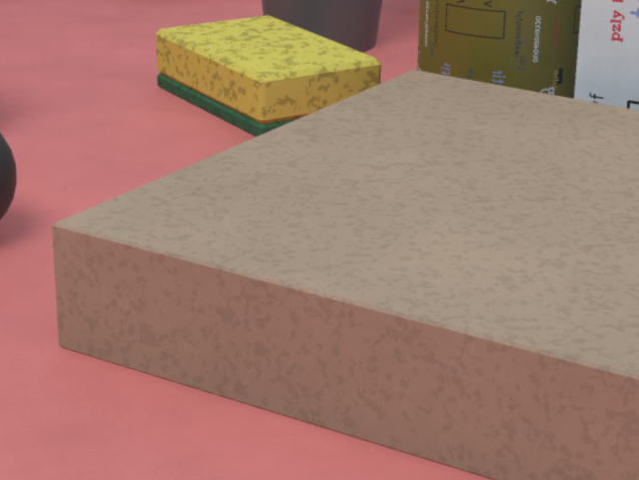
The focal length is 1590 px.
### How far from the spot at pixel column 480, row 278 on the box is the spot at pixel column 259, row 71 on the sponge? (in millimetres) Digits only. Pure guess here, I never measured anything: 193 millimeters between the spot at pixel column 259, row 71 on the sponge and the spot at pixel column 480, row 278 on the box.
245

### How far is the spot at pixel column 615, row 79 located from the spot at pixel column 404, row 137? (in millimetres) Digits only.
97

